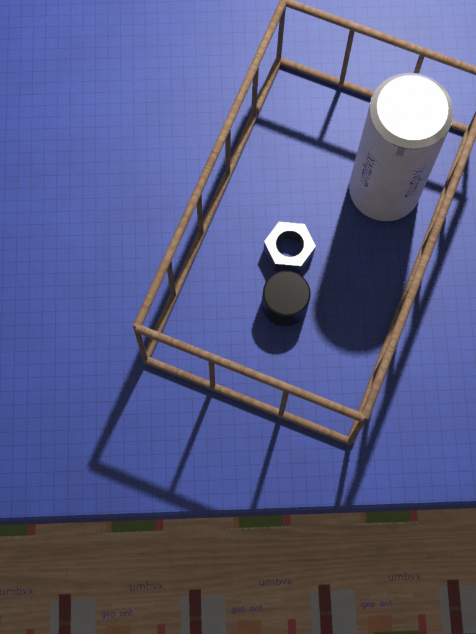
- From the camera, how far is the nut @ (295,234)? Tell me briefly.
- Approximately 81.5 centimeters.
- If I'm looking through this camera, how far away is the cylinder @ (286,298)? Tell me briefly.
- 78.4 centimeters or so.
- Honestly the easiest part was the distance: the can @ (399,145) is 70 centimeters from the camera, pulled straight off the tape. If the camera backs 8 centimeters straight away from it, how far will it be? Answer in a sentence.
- Going by the figure you gave, it's 78 centimeters.
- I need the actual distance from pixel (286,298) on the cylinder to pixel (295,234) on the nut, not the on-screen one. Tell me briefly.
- Straight line: 5.6 centimeters.
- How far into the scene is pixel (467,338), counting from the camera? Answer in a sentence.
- That's 80 centimeters.
